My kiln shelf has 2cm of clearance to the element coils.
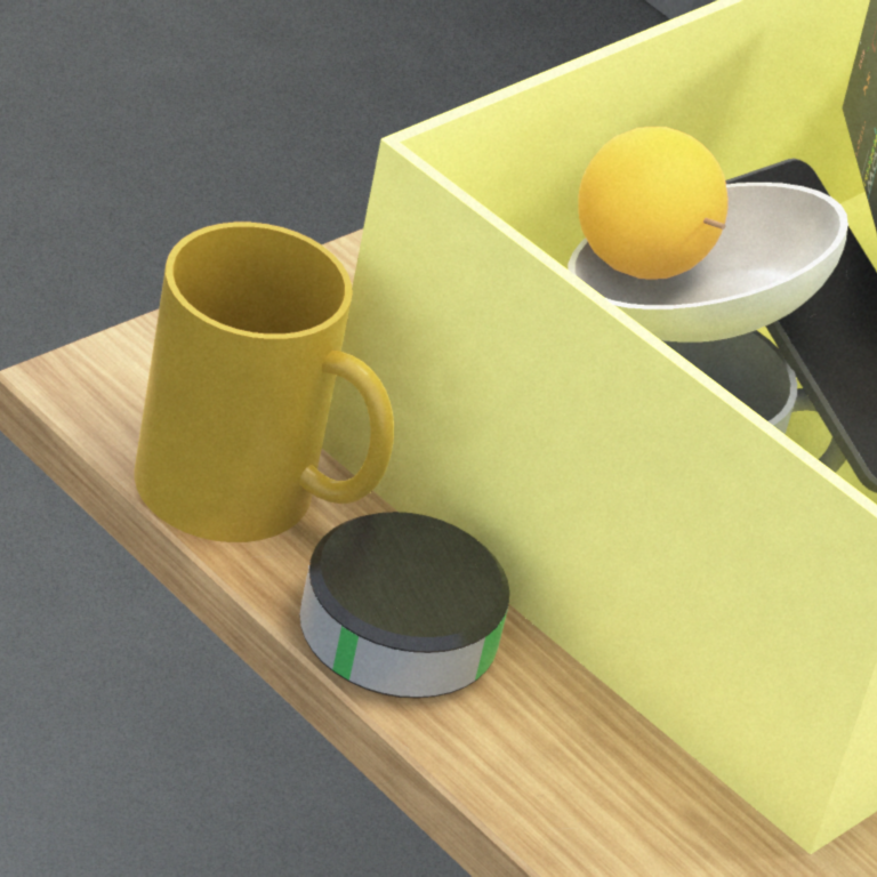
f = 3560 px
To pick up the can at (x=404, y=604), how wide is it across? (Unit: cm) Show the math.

Depth ≈ 147.7 cm
Edge pixels: (305, 585), (503, 624)
Size in pixels = √((503 − 305)² + (624 − 585)²) = 202 px
Actual size = depth × size in pixels / focal length = 147.7 × 202 / 3560 = 8.4 cm
